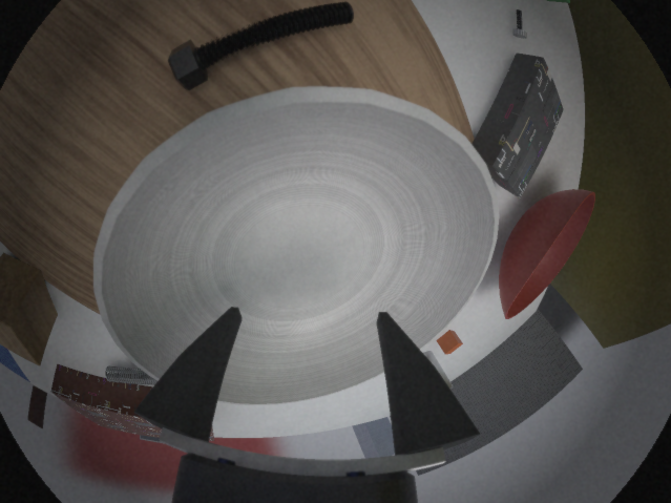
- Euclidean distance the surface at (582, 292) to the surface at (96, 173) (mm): 1217
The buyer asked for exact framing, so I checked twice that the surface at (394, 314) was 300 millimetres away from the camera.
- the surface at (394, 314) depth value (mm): 300
